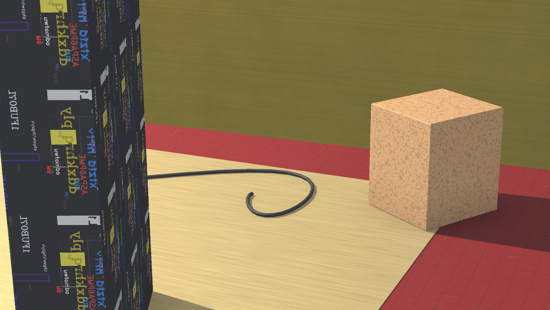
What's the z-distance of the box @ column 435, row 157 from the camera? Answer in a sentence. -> The range from the camera to the box @ column 435, row 157 is 0.91 m.
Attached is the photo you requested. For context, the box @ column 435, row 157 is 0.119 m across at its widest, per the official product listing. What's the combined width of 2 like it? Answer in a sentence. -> That comes to 0.238 m.
